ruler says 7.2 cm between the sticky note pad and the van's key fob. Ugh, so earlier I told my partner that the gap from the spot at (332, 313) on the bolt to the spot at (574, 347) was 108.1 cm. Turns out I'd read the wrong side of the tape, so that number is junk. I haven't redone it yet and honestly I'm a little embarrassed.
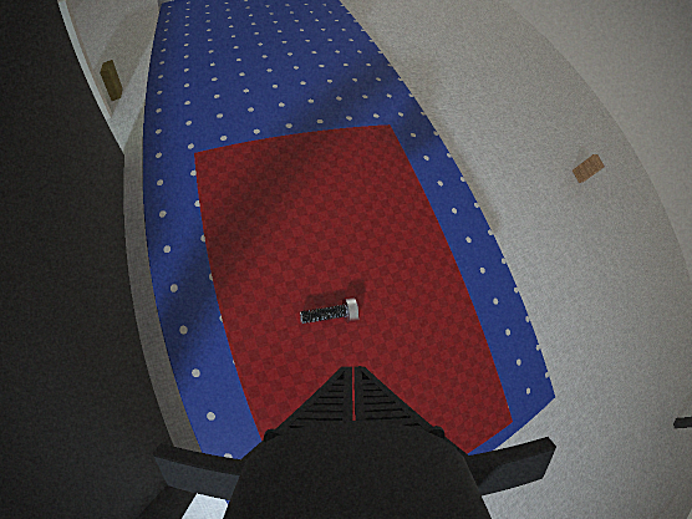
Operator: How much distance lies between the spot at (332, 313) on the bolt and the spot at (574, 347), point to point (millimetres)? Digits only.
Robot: 1506
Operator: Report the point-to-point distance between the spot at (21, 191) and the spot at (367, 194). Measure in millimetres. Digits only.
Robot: 672
